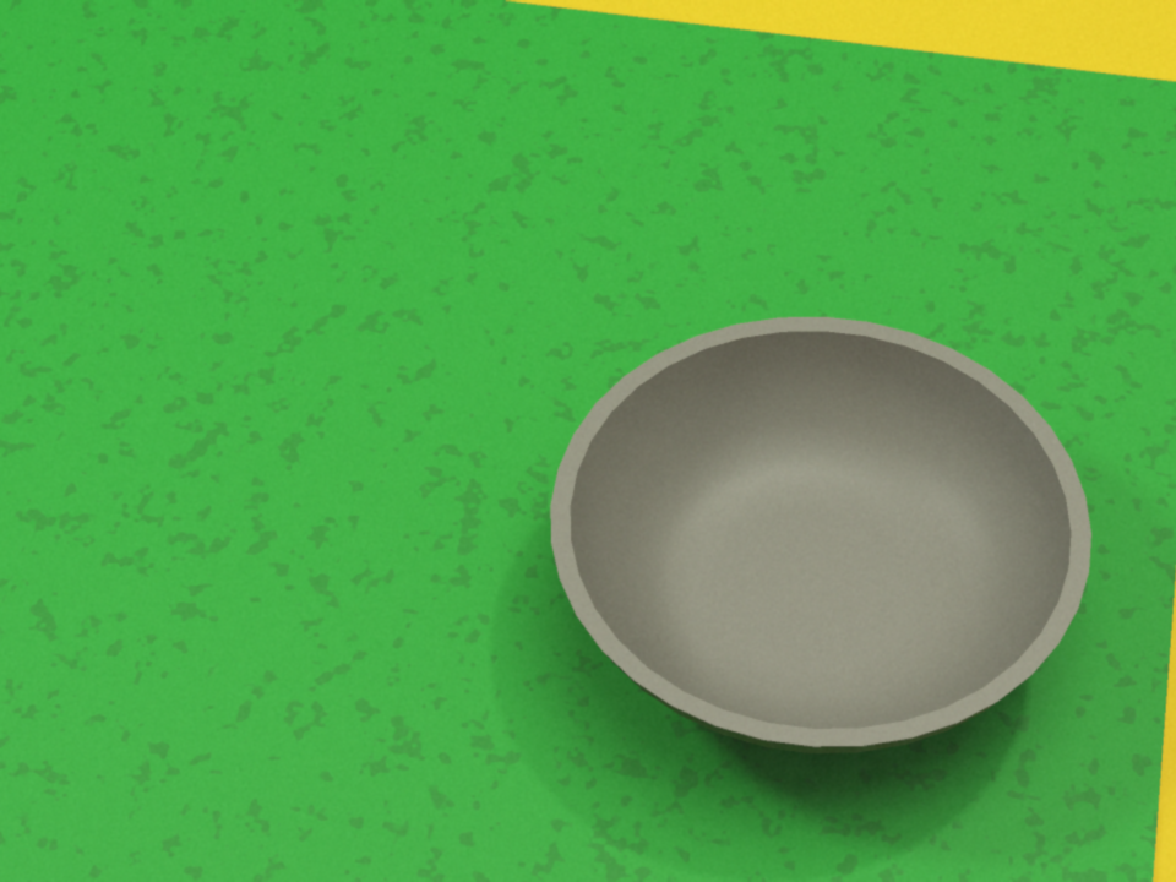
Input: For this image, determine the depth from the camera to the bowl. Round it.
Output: about 18 in
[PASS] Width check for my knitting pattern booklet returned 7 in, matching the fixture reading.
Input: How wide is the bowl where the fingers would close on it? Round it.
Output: about 3 in
